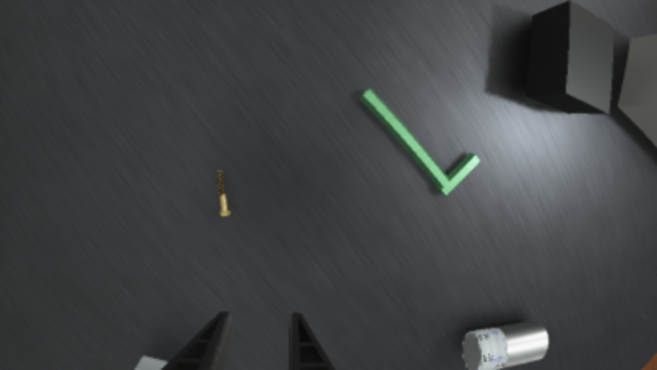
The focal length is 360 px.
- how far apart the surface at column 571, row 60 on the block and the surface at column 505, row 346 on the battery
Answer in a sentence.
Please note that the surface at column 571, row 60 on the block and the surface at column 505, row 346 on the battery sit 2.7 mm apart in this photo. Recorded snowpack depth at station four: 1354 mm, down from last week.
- It looks closer to 158 mm, so I'd double-check that 2.7 mm.
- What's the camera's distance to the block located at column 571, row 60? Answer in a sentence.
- I'd say 148 mm.
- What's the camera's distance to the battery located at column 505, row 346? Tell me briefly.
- About 180 mm.
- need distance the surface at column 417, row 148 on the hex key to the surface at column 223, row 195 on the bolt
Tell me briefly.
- Just about 98 mm.
